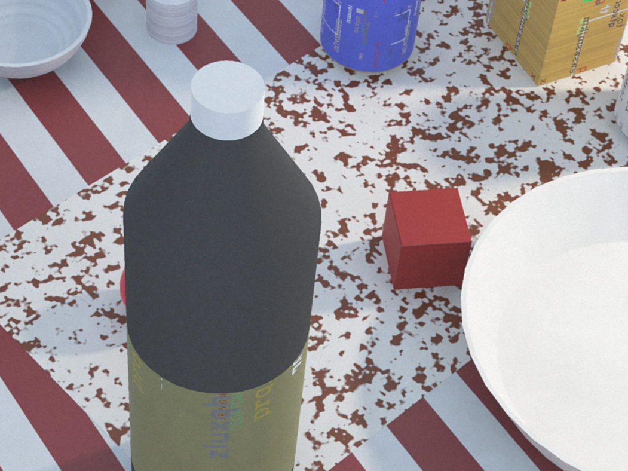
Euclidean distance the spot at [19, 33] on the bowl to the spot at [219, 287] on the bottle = 48 cm.
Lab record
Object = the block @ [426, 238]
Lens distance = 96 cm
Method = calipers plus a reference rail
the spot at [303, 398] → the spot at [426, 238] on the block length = 12 cm.
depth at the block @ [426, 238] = 96 cm.
